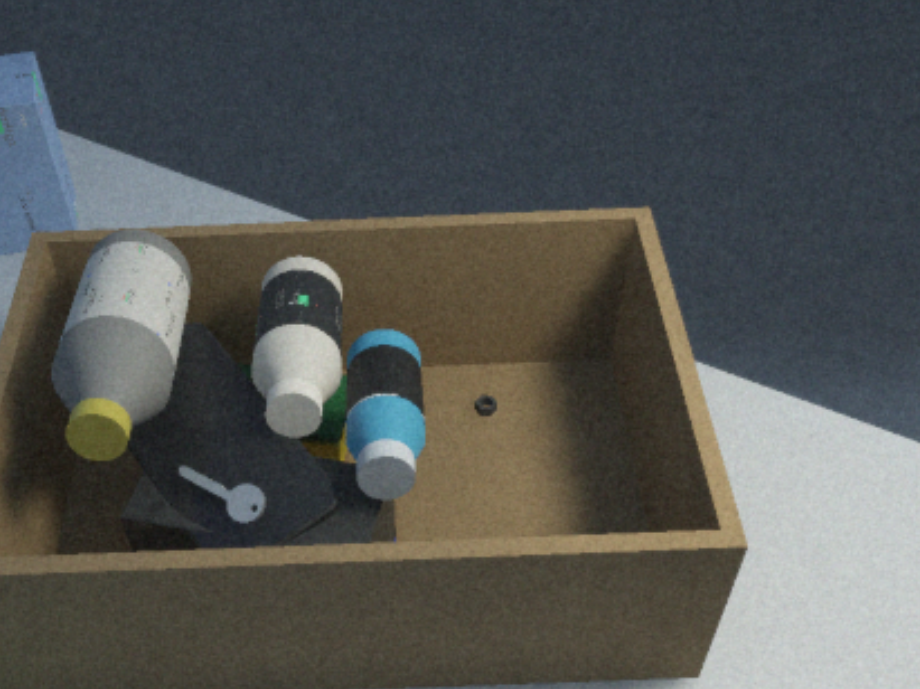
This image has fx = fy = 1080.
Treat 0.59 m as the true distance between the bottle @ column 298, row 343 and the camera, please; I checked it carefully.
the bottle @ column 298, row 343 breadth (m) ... 0.047
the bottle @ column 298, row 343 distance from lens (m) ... 0.59
